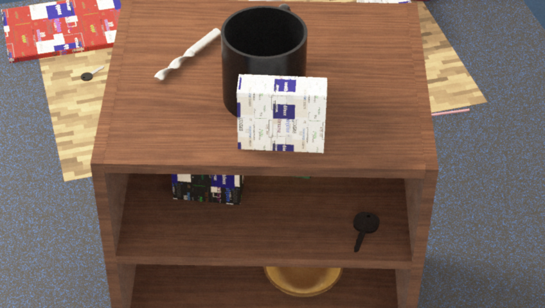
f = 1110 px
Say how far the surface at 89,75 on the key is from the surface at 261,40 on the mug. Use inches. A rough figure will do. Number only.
28
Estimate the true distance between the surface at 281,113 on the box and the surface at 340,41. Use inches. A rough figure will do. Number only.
7
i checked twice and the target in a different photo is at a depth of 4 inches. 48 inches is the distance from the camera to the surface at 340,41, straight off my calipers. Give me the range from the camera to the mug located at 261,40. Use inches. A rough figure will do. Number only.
45
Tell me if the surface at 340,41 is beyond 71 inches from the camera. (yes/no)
No
